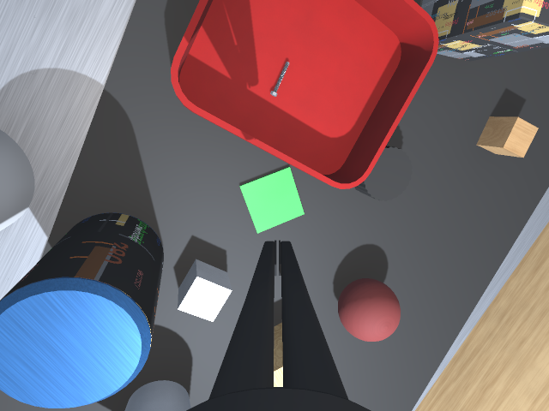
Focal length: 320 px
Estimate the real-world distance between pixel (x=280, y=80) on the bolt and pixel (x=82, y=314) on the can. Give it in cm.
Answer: 19.8 centimetres
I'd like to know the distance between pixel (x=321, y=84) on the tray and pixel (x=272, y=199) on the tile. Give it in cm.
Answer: 10.2 centimetres
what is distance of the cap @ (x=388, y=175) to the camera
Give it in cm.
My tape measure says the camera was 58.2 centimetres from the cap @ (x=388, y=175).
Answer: 58.2 centimetres
